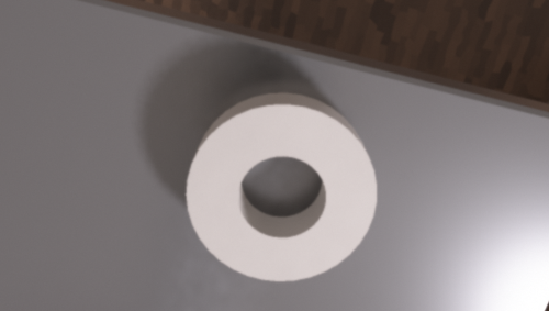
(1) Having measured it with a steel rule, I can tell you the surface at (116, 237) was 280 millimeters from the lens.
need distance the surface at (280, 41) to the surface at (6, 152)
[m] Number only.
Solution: 0.132
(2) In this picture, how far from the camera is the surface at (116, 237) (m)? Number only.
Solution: 0.28
